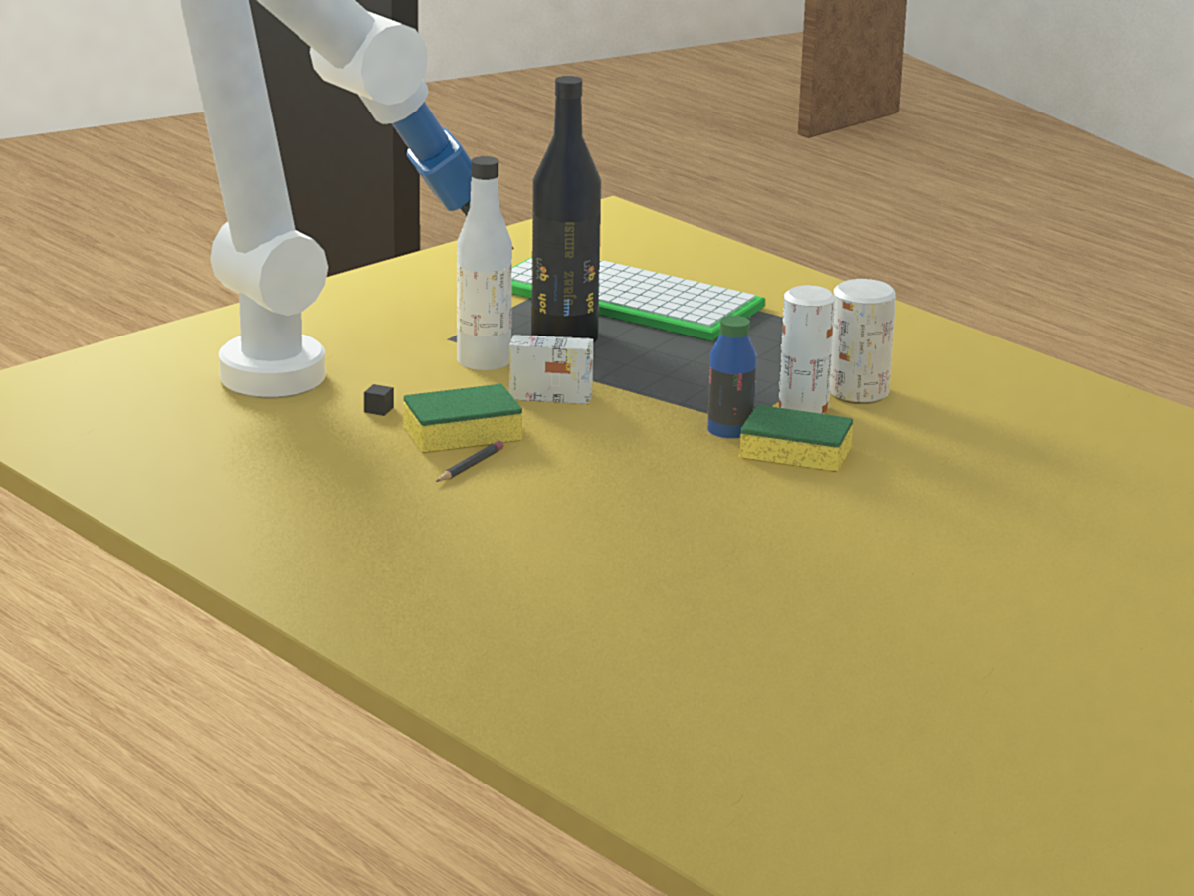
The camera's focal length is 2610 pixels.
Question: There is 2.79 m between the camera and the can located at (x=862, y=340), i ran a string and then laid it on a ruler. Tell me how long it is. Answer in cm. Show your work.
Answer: Distance from the camera = 279.0 cm (from the question)
Edges: (859, 403), (865, 279)
Size in pixels = sqrt((865 - 859)^2 + (403 - 279)^2) = 124 px
Real size = distance from the camera * size in pixels / focal length = 279.0 * 124 / 2610 = 13.3 cm
